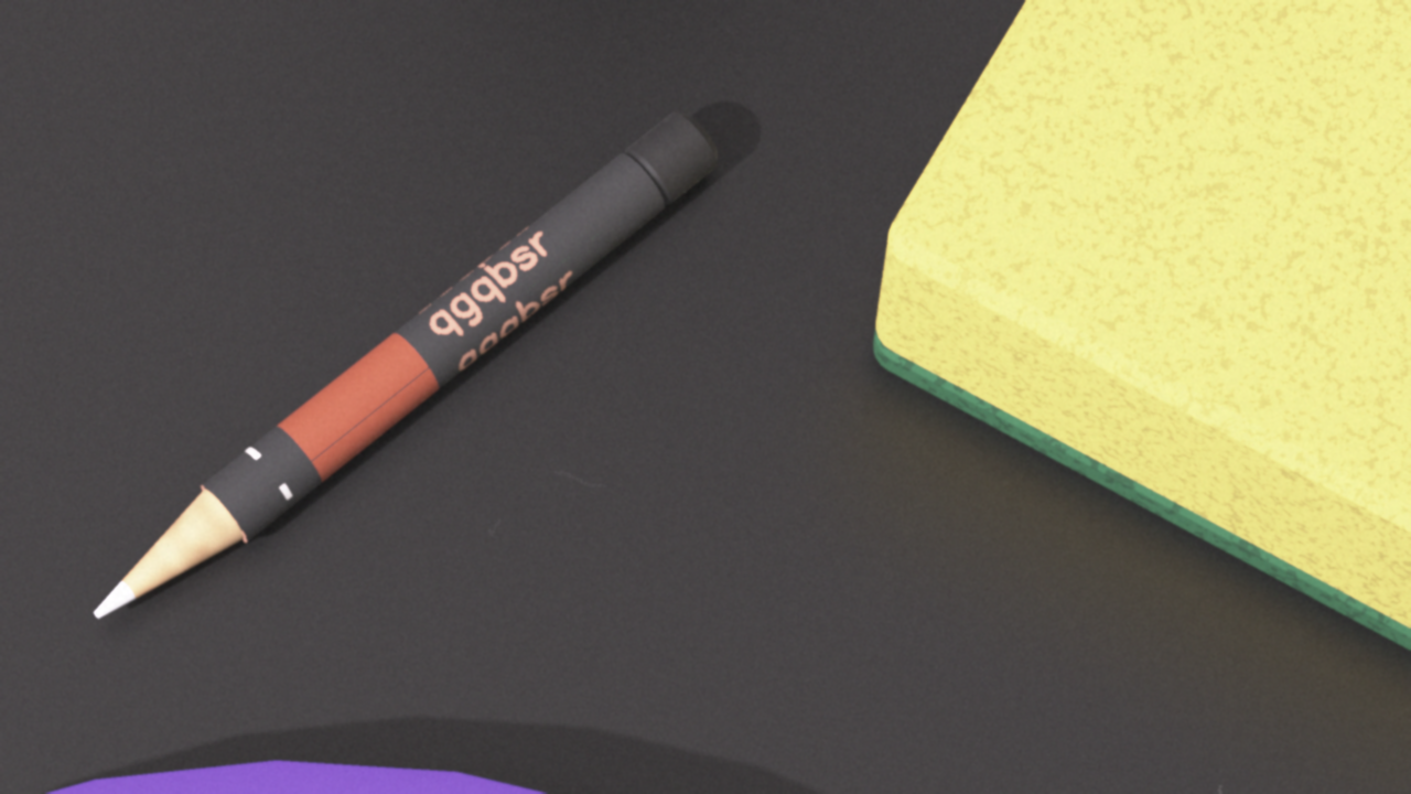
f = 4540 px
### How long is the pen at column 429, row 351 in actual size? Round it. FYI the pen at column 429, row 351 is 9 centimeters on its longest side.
9 centimeters

